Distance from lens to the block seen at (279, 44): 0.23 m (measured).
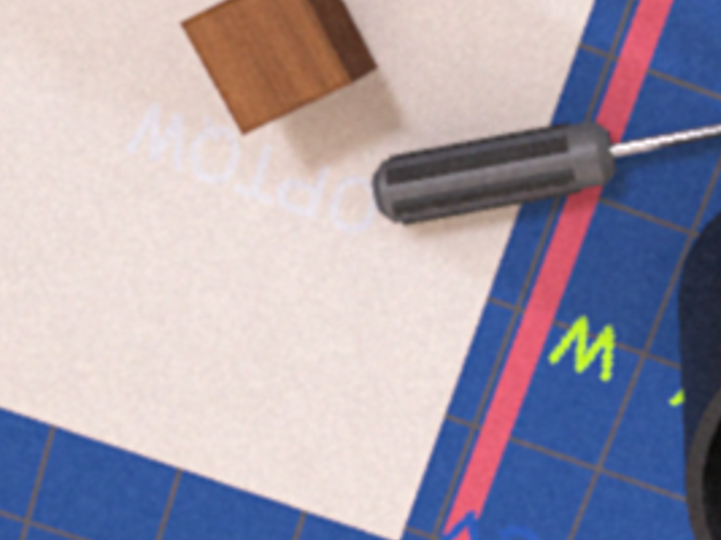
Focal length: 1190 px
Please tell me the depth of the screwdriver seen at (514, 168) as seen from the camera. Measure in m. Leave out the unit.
0.24
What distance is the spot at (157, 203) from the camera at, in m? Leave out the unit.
0.27
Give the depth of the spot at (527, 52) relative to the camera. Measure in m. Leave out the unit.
0.24
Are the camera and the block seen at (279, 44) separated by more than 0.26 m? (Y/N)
N
